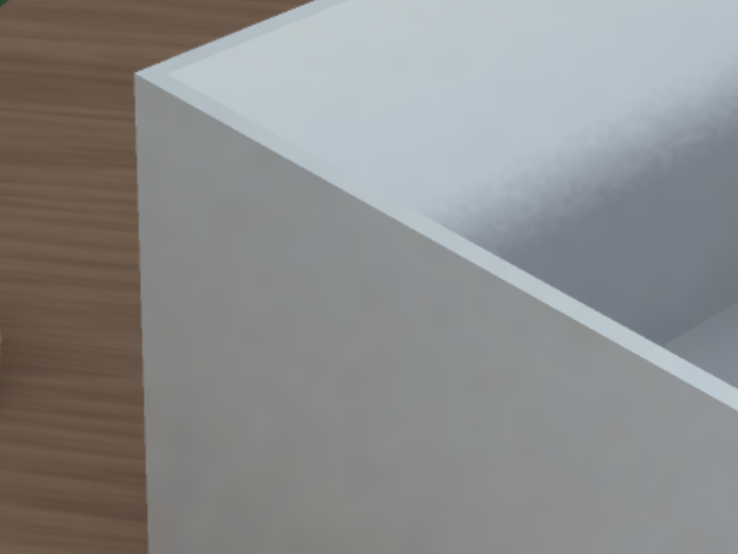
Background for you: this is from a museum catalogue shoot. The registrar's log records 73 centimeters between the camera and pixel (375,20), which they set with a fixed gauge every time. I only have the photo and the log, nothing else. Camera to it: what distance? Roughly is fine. Seen from the camera, pixel (375,20) lies at a depth of 73 centimeters.
